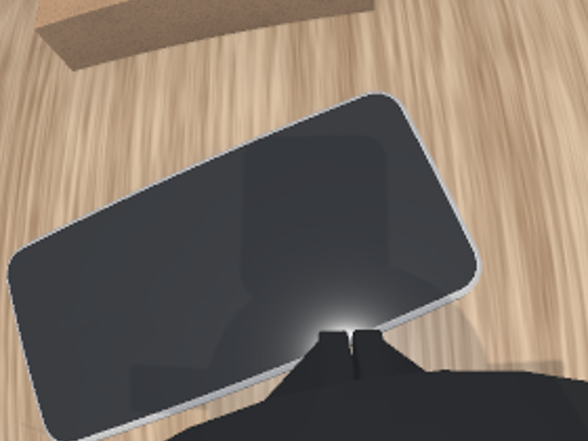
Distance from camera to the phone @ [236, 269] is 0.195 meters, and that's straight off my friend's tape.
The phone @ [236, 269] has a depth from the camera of 0.195 meters.
